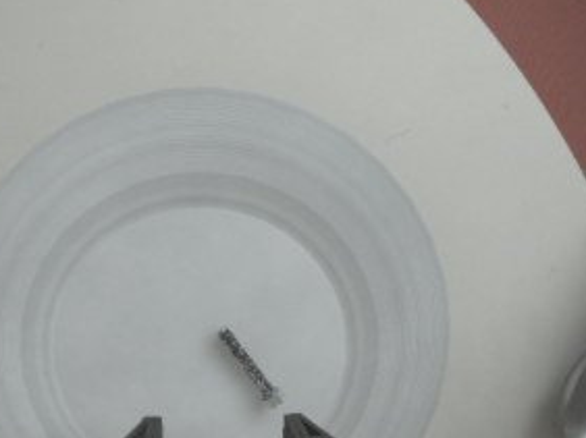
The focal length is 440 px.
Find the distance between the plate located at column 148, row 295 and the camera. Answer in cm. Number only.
18.5
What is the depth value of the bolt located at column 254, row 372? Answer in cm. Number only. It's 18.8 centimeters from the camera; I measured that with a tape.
18.8
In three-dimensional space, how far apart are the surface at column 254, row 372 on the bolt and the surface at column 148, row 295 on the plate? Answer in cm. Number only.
5.9
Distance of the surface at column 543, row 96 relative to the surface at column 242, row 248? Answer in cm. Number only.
142.3
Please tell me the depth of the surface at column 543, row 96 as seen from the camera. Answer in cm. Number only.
126
